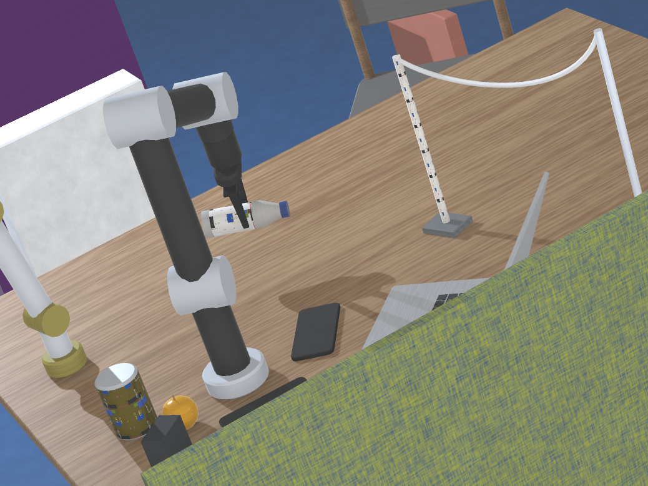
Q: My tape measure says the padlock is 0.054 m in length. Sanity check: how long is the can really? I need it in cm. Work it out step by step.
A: Depth: about 321.3 cm
Edge pixels: (111, 366), (141, 436)
Size in pixels = sqrt((141 - 111)^2 + (436 - 366)^2) = 76 px
Focal length: about 1950 px
True size = depth * size in pixels / focal length = 321.3 * 76 / 1950 = 12.5 cm
